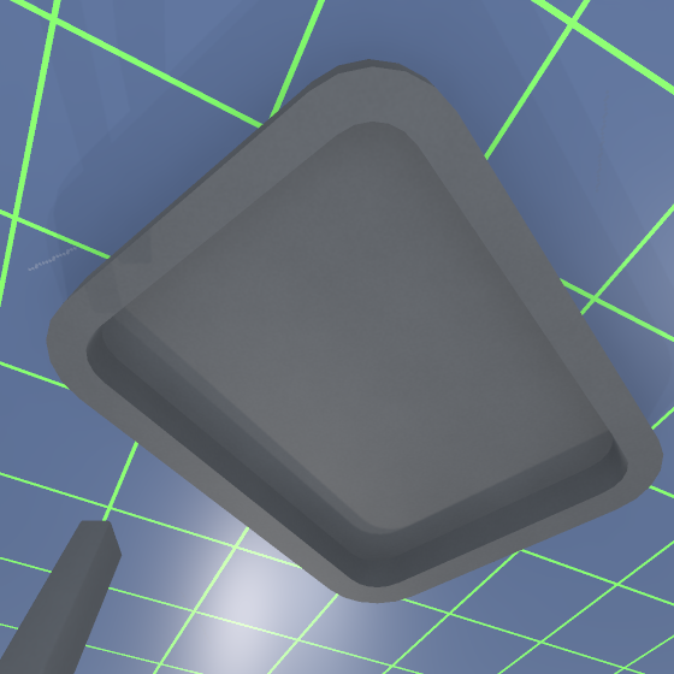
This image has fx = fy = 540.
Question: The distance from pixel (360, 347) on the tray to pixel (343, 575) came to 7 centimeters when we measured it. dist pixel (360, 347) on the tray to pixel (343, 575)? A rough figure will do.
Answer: 7 centimeters

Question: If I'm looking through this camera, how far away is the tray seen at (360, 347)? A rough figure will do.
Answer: Approximately 12 centimeters

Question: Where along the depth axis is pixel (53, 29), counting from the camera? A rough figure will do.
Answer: Approximately 9 centimeters

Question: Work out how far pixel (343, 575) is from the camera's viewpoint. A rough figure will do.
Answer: Approximately 15 centimeters

